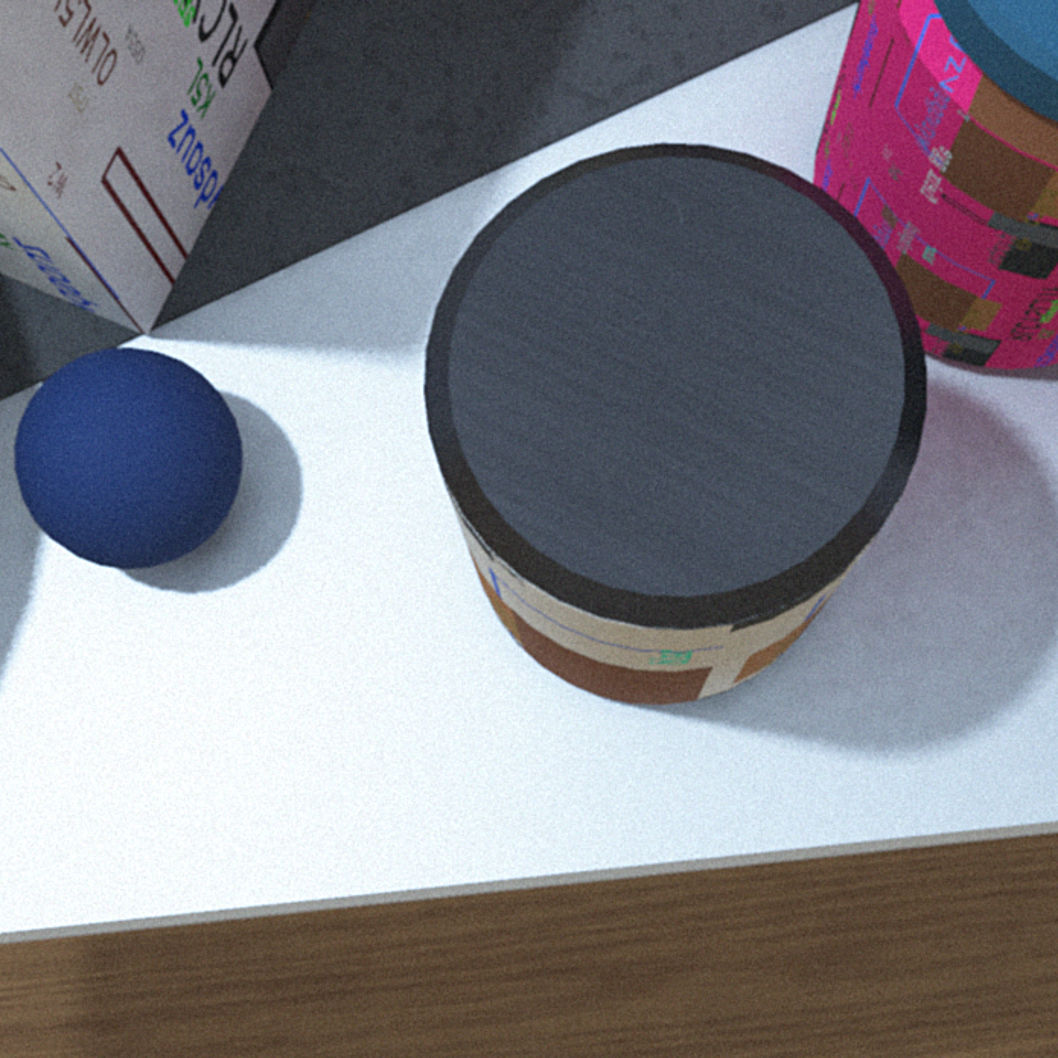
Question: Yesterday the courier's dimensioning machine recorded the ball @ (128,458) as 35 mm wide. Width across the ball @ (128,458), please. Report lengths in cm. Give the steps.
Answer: Real size = 3.5 cm, as given
So the width is 3.5 cm.
